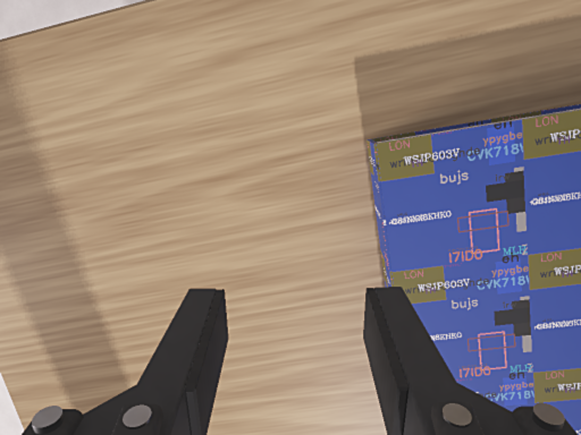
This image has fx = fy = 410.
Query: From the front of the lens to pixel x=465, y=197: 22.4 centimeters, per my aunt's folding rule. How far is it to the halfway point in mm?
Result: 112
